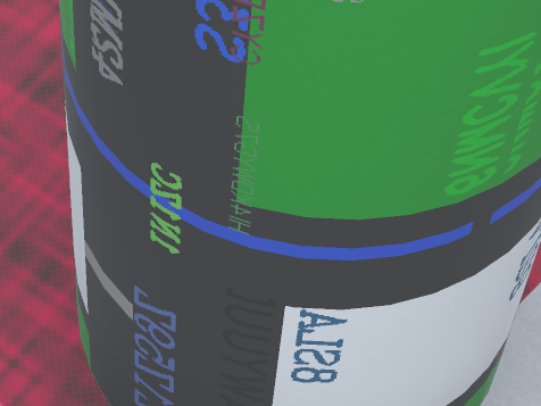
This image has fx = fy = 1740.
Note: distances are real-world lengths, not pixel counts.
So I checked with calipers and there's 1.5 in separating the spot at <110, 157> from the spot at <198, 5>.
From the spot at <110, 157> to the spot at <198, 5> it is 1.5 in.
